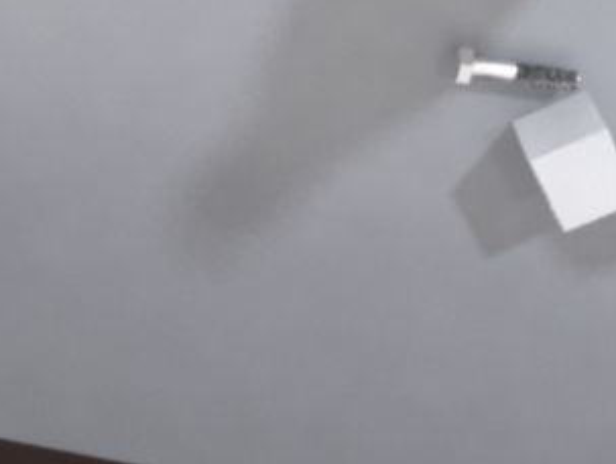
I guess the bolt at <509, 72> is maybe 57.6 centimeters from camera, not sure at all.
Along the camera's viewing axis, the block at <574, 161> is 38.8 centimeters out.
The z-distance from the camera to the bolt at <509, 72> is 38.7 centimeters.
